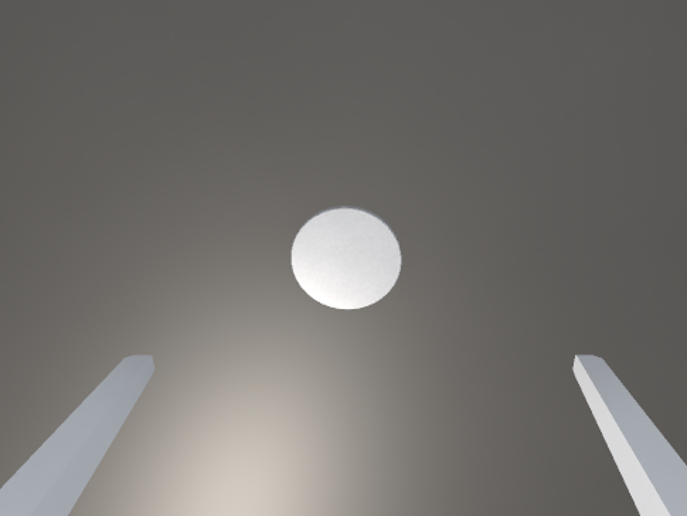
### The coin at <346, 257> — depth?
12 centimetres.

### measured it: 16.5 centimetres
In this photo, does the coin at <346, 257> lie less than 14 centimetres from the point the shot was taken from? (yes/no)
No.

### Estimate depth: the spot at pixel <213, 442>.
20.3 centimetres.

